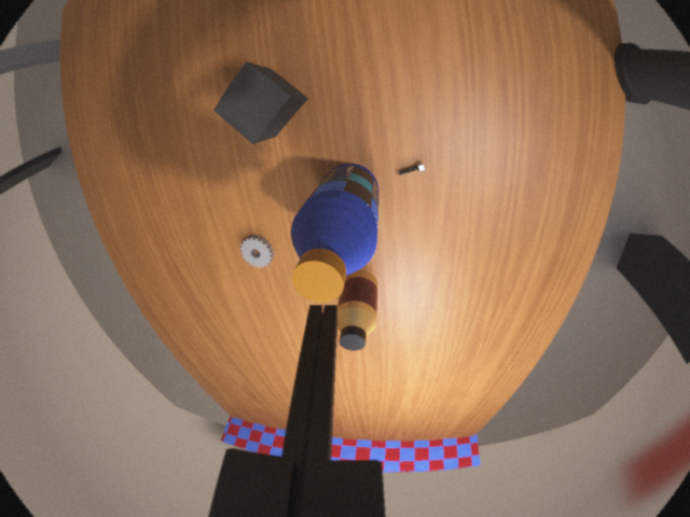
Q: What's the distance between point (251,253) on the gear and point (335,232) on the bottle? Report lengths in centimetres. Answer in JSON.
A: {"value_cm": 22.4}
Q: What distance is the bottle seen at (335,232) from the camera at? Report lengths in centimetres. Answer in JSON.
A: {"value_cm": 15.4}
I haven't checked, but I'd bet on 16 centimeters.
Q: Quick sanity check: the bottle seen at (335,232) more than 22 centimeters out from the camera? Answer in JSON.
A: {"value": false}
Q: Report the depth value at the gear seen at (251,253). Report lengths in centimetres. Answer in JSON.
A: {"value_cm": 33.9}
